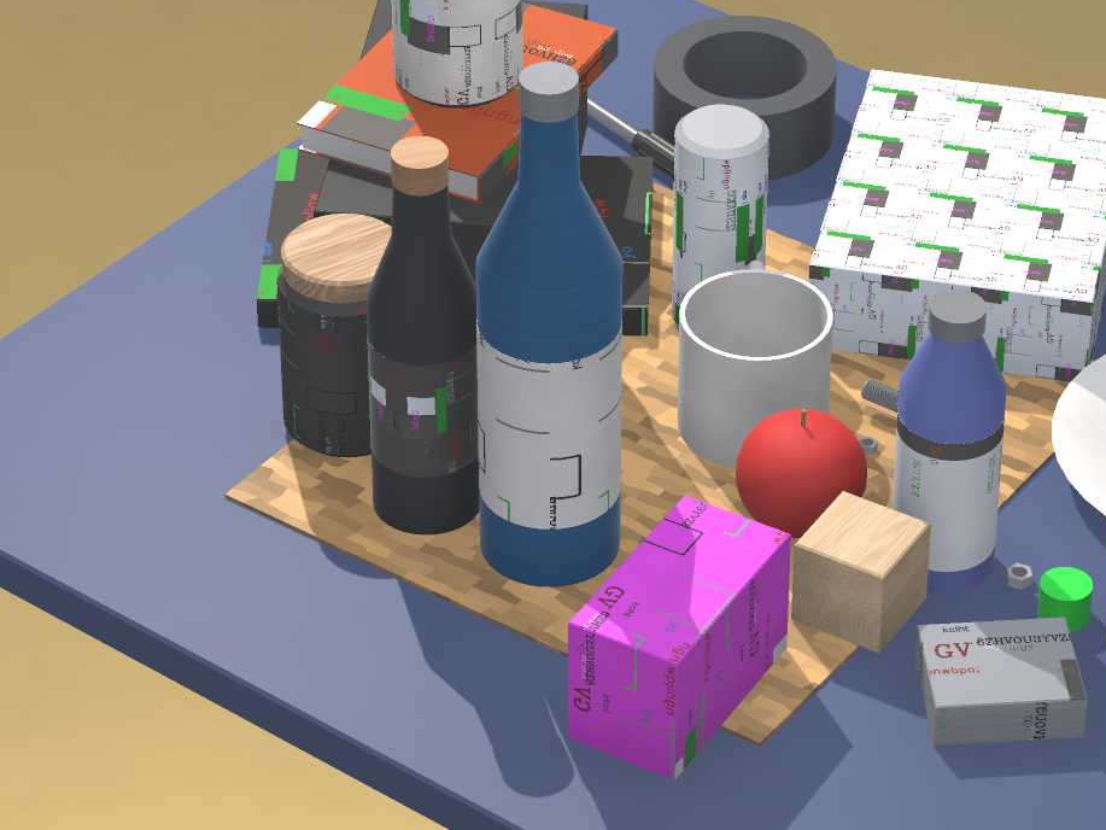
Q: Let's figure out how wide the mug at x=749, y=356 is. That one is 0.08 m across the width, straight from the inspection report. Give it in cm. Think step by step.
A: True size = 8.0 cm (given)
So the width is 8.0 cm.
